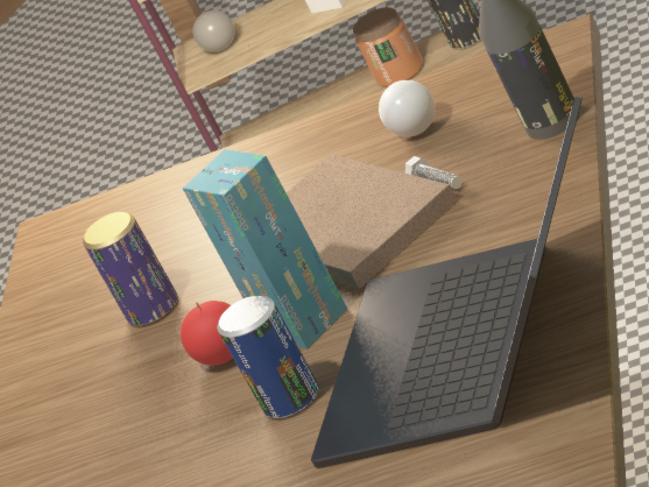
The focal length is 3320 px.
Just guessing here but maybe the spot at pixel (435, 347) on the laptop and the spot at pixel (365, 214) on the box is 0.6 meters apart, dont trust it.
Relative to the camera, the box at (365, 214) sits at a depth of 3.77 meters.
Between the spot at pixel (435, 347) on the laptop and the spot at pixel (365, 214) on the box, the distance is 0.31 meters.
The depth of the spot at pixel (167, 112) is 6.06 meters.
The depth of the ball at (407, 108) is 3.88 meters.
